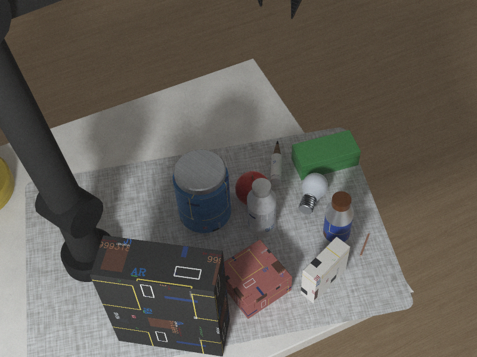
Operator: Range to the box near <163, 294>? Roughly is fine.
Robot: Roughly 34 inches.
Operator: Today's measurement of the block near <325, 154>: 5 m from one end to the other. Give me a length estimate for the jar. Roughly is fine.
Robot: Roughly 6 inches.
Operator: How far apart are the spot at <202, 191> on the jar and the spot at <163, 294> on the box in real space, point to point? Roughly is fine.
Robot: Roughly 9 inches.
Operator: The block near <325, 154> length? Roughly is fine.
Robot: I think there's been a mix-up: it looks like 5 inches, not 5 m.
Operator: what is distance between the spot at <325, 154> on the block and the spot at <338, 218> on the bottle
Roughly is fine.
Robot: Roughly 7 inches.
